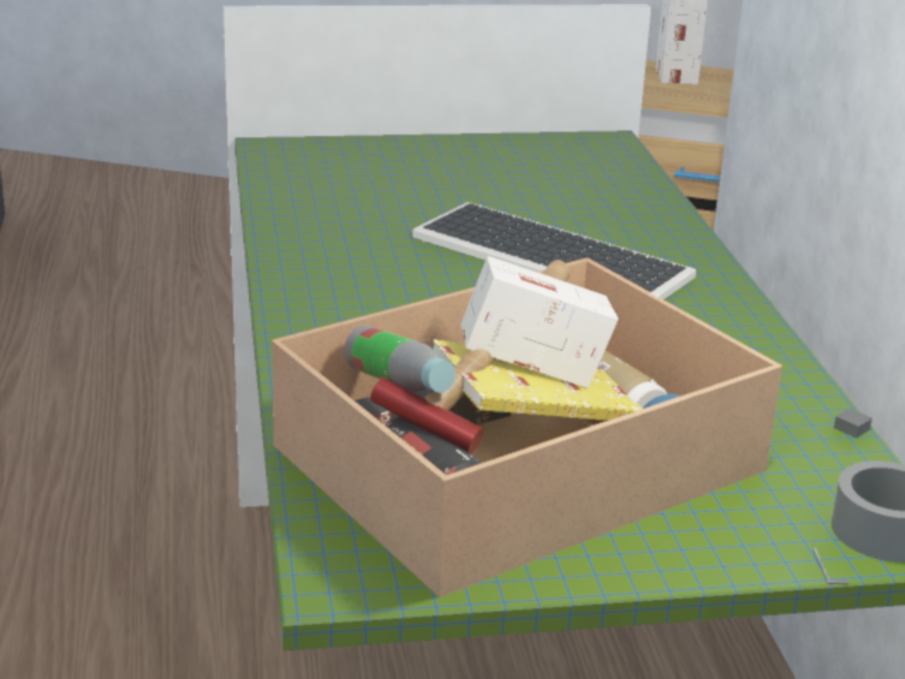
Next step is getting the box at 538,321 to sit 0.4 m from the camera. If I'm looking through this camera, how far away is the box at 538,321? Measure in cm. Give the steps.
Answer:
Real size ~ 14.1 cm
Edges: (471, 300), (606, 346)
Size in pixels = sqrt((606 - 471)**2 + (346 - 300)**2) = 143 px
Focal length ~ 1490 px
Distance from the camera = focal length * real size / size in pixels = 1490 * 14.1 / 143 = 146.9 cm
